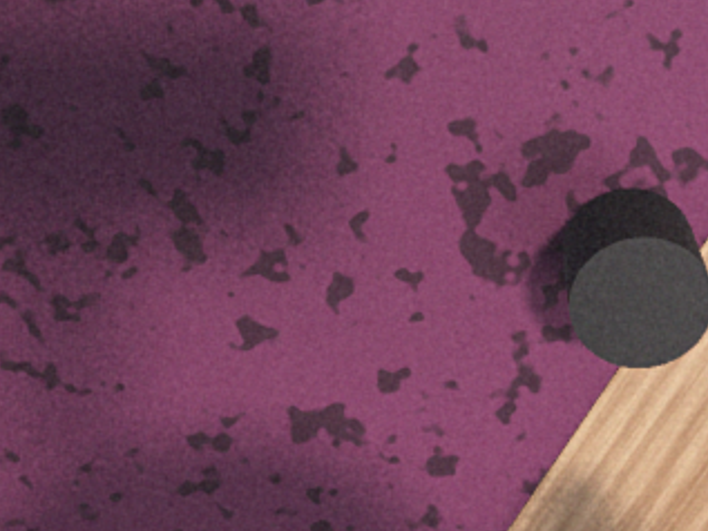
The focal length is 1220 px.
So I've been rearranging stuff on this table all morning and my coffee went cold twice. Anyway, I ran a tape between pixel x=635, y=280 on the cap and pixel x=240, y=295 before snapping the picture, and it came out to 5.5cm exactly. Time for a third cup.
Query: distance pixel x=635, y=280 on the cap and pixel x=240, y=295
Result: 5.5cm
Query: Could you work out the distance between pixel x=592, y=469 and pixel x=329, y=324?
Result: 4.3cm
